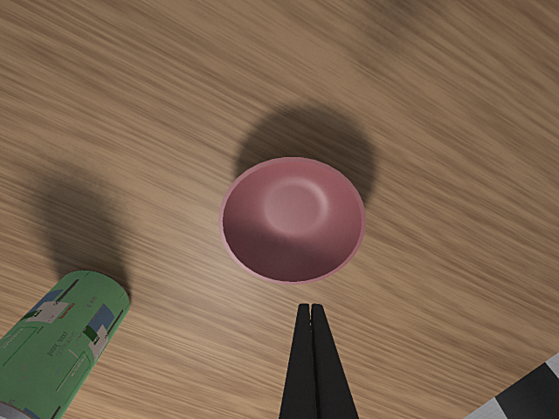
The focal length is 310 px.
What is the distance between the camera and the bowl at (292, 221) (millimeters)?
246 mm.
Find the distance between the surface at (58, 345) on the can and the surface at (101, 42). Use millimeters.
207 mm.
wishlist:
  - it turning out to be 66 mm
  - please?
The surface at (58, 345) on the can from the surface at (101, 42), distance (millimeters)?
207 mm.
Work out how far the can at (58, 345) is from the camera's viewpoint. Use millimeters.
215 mm.
